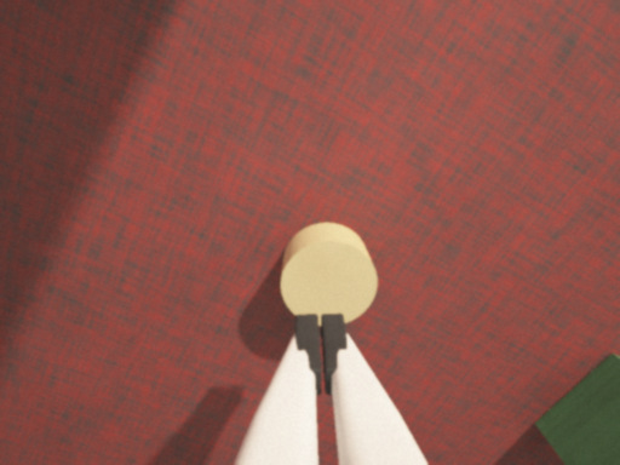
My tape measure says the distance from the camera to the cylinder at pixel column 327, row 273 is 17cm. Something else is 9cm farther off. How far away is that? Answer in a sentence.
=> That comes to 26cm.
